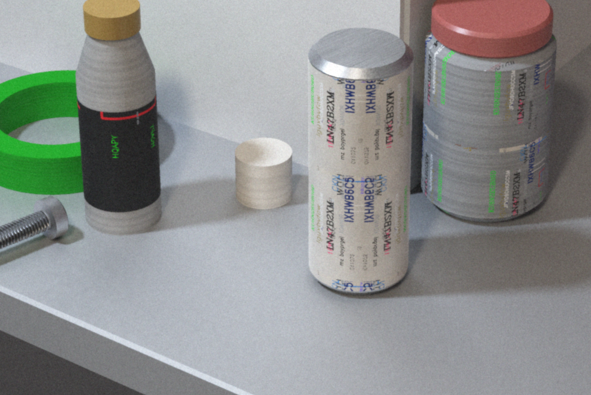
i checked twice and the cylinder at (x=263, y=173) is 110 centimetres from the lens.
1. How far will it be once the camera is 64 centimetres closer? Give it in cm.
It works out to 46 centimetres.
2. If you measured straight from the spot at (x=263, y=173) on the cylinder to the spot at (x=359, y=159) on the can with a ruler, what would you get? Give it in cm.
11.9 centimetres
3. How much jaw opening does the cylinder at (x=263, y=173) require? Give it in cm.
3.1 centimetres
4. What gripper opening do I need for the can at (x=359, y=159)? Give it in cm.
5.1 centimetres wide.
